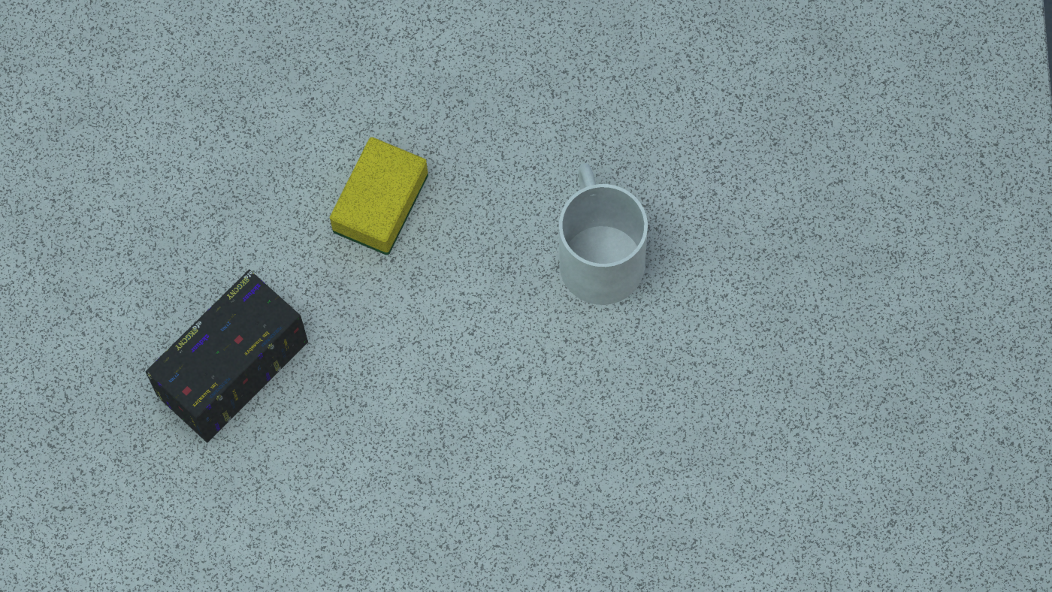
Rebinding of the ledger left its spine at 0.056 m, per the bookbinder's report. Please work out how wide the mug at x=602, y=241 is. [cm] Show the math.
Distance from the camera ≈ 248.6 cm
Opposite edges: (559, 231), (646, 237)
Apparent span = √((646 − 559)² + (237 − 231)²) = 87 px
Focal length ≈ 2770 px
Real span = distance from the camera × apparent span ÷ focal length = 248.6 × 87 ÷ 2770 = 7.8 cm
